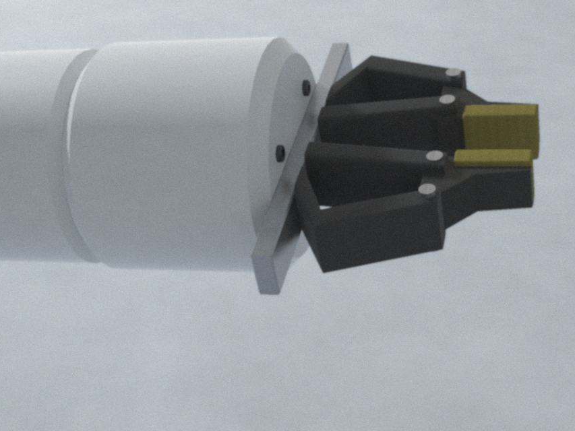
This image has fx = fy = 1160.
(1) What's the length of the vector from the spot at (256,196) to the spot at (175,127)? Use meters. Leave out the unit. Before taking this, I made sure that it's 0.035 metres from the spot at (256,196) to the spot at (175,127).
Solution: 0.035
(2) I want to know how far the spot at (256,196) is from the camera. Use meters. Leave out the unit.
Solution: 0.375
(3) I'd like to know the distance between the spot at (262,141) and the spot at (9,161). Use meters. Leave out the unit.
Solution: 0.091
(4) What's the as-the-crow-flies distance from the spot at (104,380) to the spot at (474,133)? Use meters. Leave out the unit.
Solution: 0.285
